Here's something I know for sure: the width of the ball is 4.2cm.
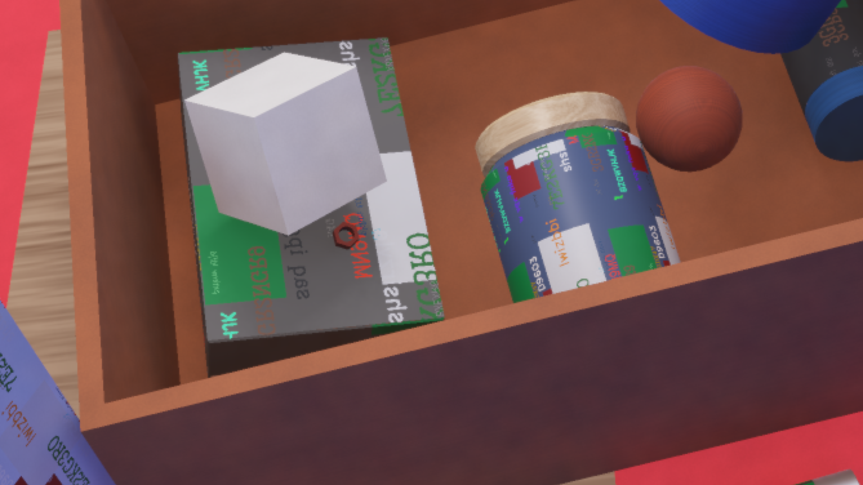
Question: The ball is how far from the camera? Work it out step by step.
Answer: Real size ≈ 4.2 cm (your figure)
Endpoints: (636, 118), (742, 118)
Size in the image = 742 - 636 = 106 px
Focal length ≈ 1870 px
Depth = focal length * real size / size in the image = 1870 * 4.2 / 106 = 74.1 cm
